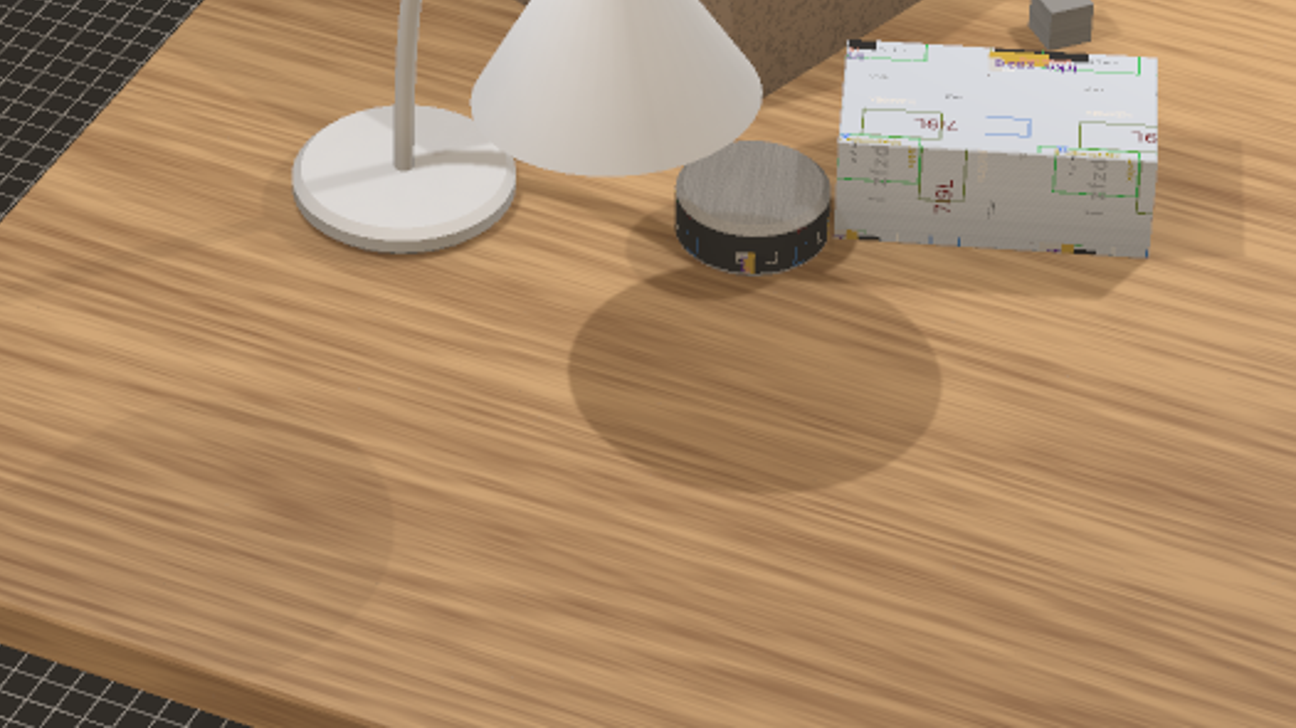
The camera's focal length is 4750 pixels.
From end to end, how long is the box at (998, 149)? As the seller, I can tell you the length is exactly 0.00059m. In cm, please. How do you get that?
0.00059m can't be right, so I'll go by the picture.
Distance from the camera ≈ 256.5 cm
Opposite edges: (841, 139), (1156, 158)
Span in pixels = √((1156 - 841)² + (158 - 139)²) = 316 px
Real span = distance from the camera · span in pixels / focal length = 256.5 · 316 / 4750 = 17.1 cm
